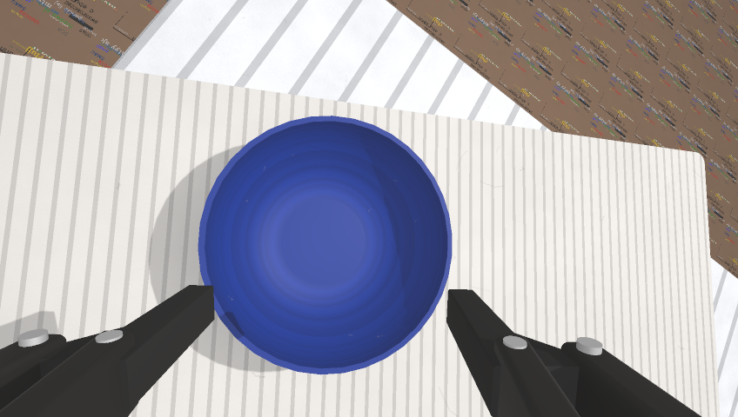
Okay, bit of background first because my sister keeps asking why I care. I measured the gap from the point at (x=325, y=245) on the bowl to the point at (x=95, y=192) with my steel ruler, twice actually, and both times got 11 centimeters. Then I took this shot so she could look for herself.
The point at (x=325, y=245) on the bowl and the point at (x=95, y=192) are 11 centimeters apart.
